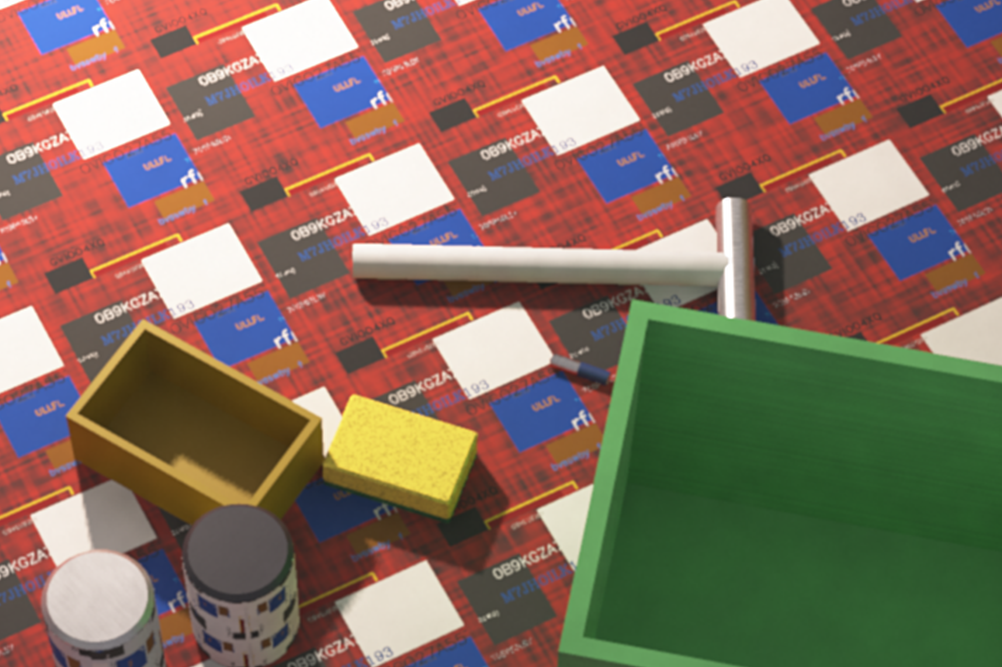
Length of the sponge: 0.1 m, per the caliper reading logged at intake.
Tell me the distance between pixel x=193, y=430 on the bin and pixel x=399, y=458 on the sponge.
0.16 m

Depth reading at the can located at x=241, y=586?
1.94 m

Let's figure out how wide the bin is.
0.11 m

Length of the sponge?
0.1 m

